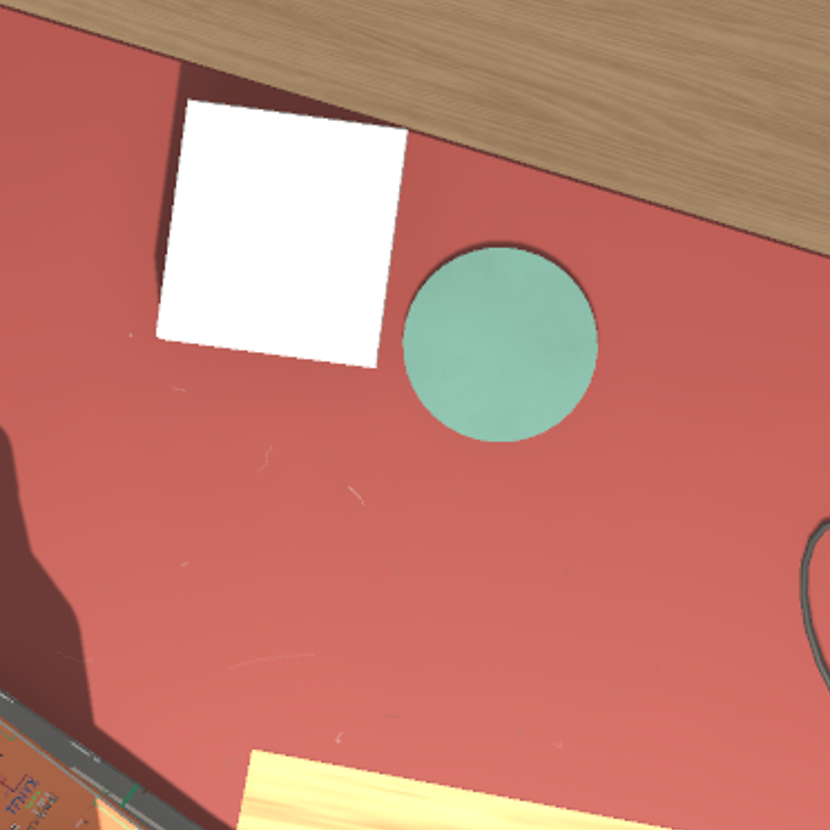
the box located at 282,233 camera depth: 1.78 meters
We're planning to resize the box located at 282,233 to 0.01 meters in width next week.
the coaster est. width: 0.09 meters
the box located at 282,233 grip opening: 0.1 meters
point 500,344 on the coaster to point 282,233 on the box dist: 0.12 meters
